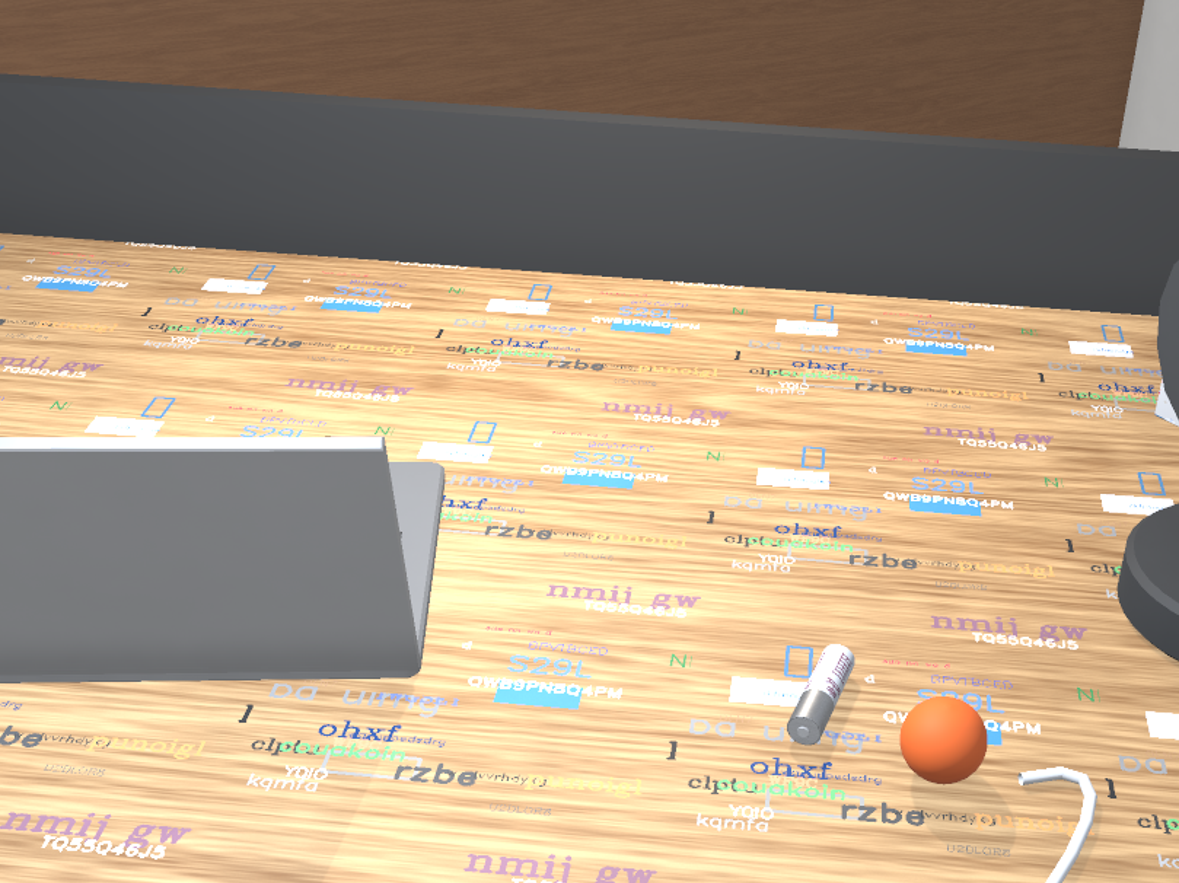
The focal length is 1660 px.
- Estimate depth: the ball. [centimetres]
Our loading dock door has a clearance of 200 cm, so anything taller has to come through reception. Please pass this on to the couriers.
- 79.3 cm
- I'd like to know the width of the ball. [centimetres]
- 4.2 cm
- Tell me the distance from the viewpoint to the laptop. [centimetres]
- 77.2 cm
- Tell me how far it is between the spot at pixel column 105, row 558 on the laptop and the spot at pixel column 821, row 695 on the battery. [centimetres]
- 35.3 cm
